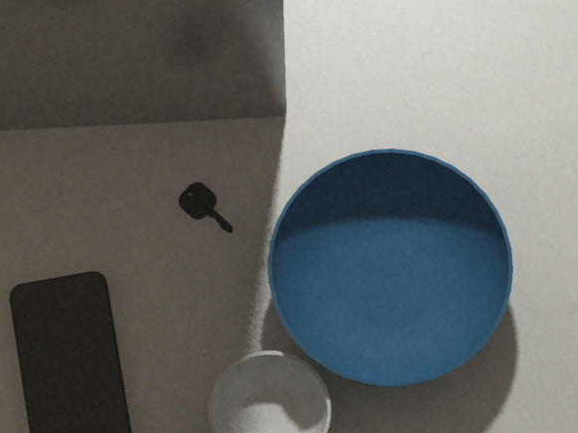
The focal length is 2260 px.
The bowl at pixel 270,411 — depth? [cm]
176 centimetres
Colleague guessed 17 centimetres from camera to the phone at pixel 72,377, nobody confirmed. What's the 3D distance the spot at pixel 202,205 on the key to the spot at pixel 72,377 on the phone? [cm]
17 centimetres
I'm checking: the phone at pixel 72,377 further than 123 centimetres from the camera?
Yes
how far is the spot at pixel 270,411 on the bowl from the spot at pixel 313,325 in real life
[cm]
7 centimetres
